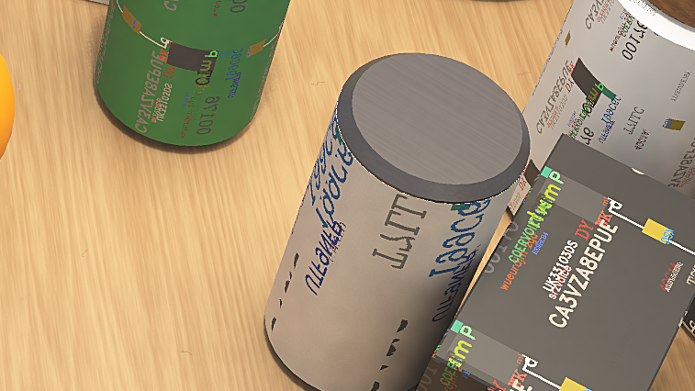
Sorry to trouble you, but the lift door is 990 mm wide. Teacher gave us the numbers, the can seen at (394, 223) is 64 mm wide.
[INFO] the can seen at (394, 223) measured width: 64 mm
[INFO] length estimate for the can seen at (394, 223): 131 mm
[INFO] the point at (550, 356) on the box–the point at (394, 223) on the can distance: 67 mm
